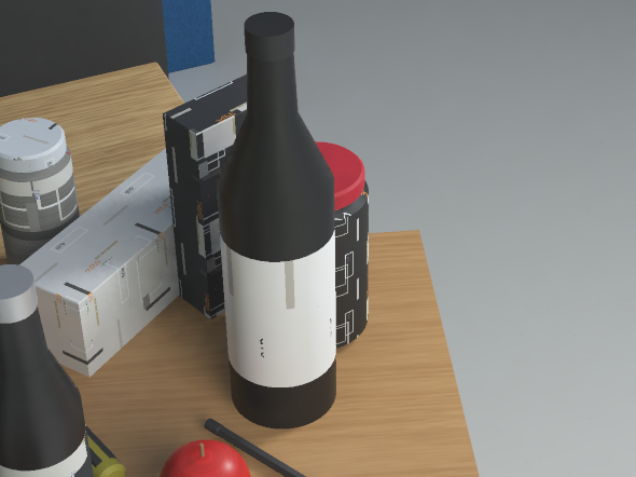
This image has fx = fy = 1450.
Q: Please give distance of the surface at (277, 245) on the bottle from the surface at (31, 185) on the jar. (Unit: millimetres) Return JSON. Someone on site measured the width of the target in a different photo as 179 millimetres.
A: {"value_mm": 246}
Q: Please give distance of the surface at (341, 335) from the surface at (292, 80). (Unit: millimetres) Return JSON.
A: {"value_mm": 254}
